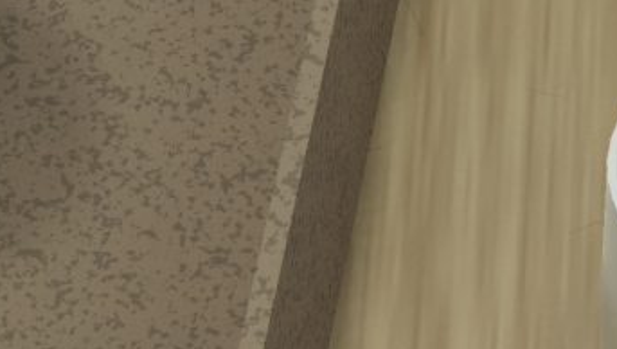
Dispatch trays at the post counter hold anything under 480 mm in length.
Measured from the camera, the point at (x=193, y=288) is 1123 mm away.
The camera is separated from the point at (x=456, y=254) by 1130 mm.
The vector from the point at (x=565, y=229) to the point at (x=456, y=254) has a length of 36 mm.
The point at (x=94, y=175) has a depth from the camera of 1151 mm.
